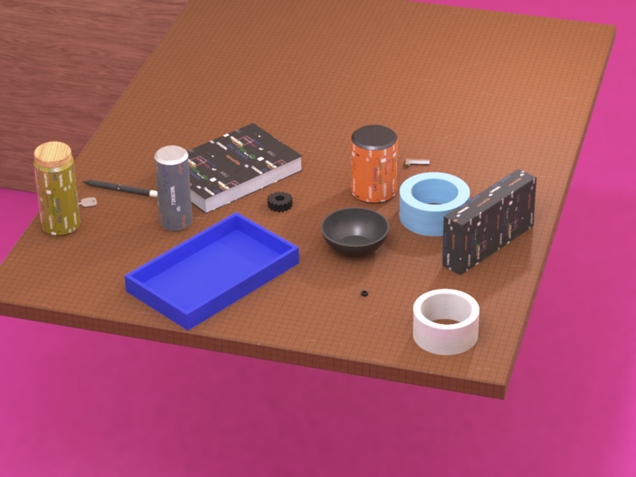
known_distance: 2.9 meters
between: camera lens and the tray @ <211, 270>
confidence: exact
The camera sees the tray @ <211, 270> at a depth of 2.9 meters.
